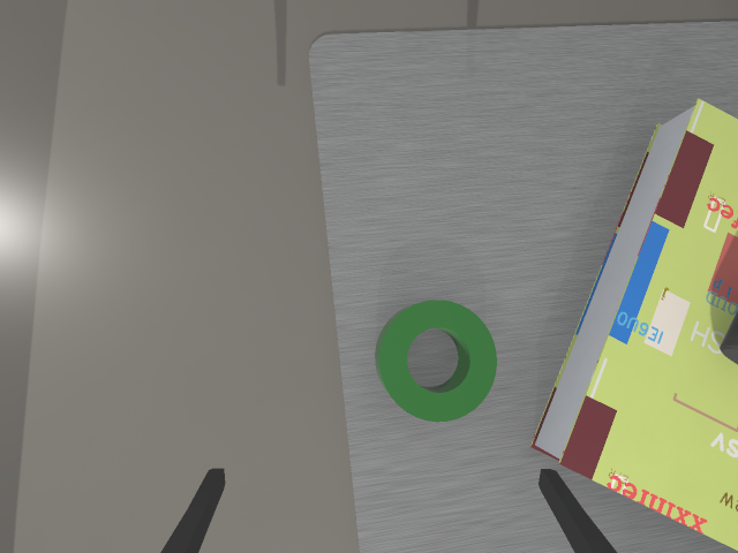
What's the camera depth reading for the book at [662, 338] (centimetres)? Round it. 21 cm.
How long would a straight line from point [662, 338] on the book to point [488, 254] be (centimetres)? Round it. 10 cm.
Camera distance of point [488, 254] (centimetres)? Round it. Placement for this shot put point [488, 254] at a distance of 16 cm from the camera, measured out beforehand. 16 cm.
